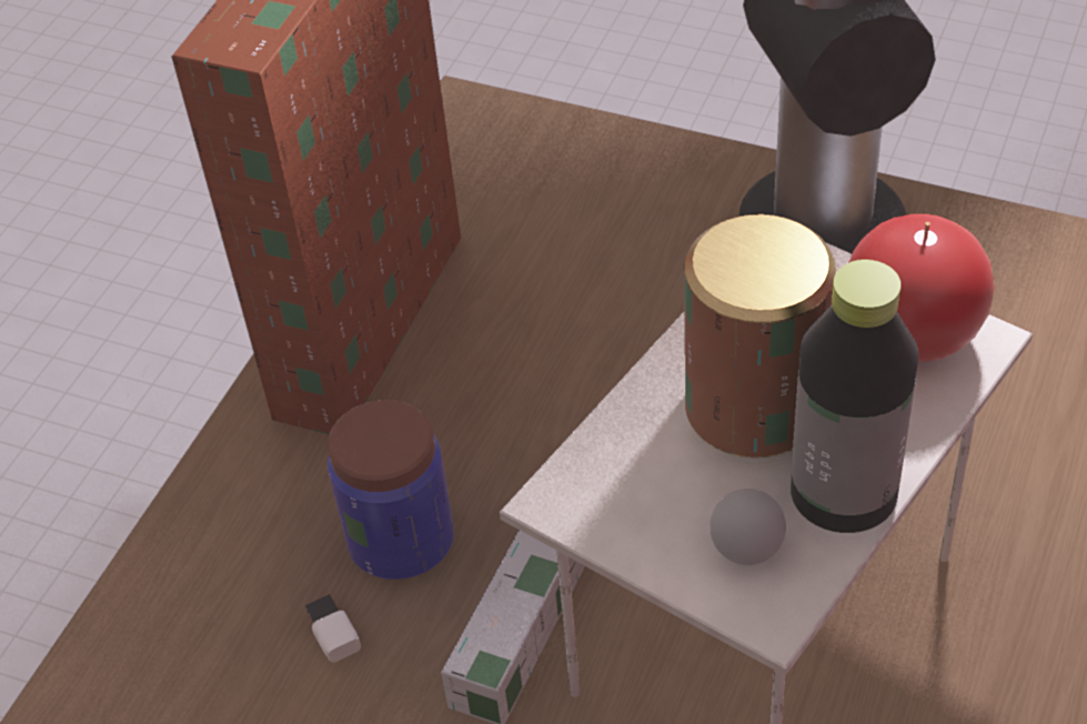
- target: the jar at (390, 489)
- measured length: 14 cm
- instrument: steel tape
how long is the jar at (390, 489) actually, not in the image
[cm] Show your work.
Physical size ≈ 14.0 cm (from the question)
So the length is 14.0 cm.
